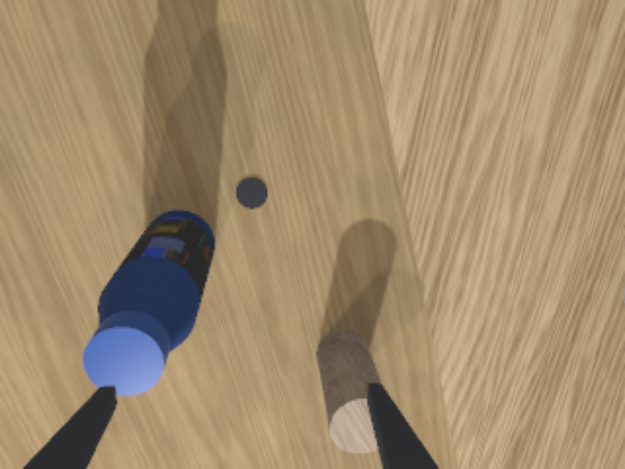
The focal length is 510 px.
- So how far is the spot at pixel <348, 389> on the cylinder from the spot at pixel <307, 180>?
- 125mm.
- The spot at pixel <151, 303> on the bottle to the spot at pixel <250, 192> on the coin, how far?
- 118mm.
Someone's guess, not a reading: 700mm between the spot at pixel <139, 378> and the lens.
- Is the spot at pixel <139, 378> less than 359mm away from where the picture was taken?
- Yes.
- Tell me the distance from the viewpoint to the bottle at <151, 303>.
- 210mm.
